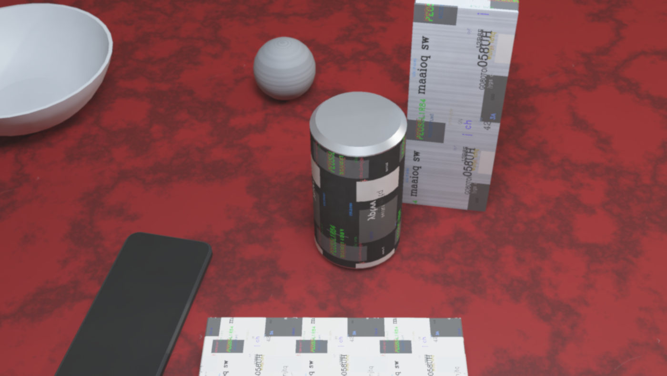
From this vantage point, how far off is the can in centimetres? About 55.3 cm
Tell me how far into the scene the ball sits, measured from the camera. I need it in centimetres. About 72.9 cm
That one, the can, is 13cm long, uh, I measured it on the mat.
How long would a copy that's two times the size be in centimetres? 26 cm
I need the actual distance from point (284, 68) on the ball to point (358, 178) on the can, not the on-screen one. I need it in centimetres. About 20.7 cm
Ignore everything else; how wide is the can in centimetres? About 6.2 cm
